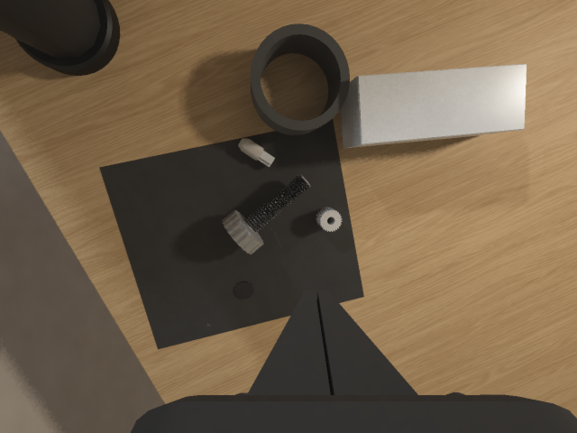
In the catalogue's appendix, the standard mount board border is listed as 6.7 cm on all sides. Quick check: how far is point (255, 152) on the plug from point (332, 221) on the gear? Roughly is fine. The distance from point (255, 152) on the plug to point (332, 221) on the gear is 11 cm.
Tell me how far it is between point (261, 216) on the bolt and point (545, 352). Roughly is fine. The Euclidean distance from point (261, 216) on the bolt to point (545, 352) measures 44 cm.
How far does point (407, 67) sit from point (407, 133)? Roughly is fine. Between point (407, 133) and point (407, 67), the distance is 10 cm.
